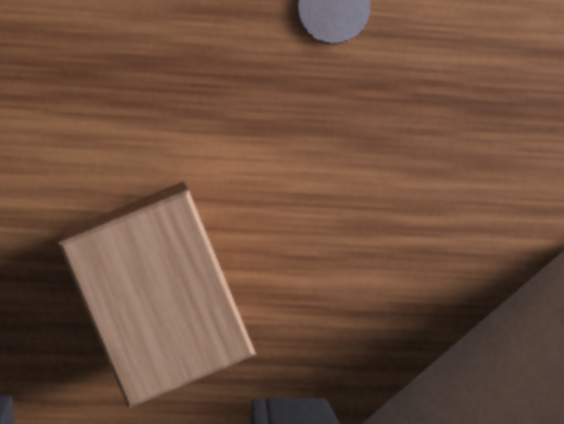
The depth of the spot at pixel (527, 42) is 18.1 cm.
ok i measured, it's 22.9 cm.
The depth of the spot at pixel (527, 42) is 22.9 cm.
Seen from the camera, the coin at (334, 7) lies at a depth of 21.4 cm.
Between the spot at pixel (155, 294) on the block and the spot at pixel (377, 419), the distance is 9.2 cm.
